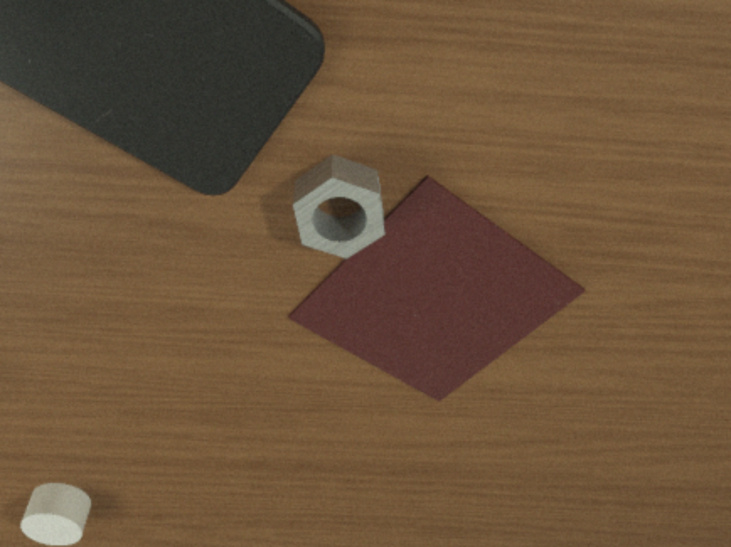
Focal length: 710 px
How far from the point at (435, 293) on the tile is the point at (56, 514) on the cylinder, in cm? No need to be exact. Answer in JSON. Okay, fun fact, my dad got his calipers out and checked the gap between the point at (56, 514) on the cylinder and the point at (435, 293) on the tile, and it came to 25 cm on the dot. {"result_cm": 25}
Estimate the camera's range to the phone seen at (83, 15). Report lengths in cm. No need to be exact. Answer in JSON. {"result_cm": 23}
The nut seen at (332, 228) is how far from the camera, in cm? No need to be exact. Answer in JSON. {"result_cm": 28}
